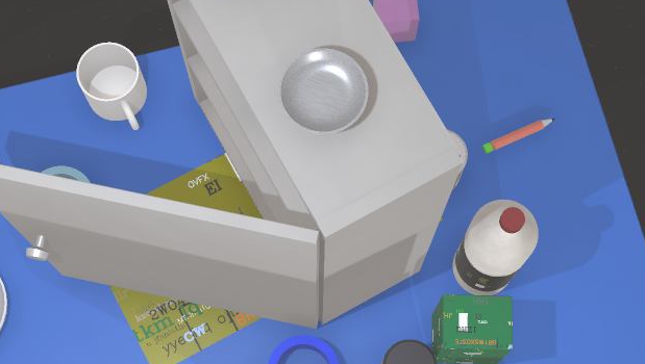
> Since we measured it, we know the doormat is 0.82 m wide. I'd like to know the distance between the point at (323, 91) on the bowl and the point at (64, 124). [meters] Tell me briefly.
0.73 m
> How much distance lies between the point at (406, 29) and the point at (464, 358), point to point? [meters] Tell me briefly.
Around 0.5 m, point to point.
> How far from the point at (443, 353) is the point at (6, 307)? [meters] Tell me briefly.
Looks like 0.61 m.
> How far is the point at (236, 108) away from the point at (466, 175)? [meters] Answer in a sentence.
It comes to 0.52 m.
